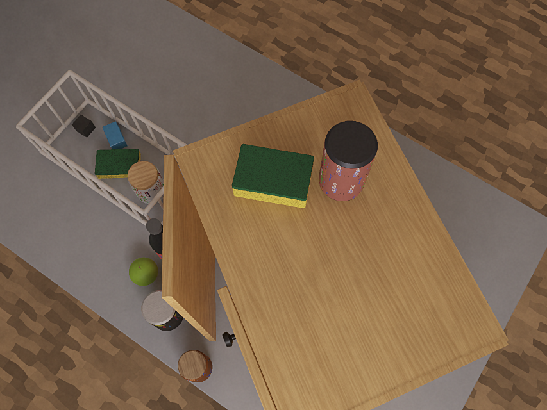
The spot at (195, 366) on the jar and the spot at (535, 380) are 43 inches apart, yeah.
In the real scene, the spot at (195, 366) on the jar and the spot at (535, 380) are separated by 43 inches, point to point.
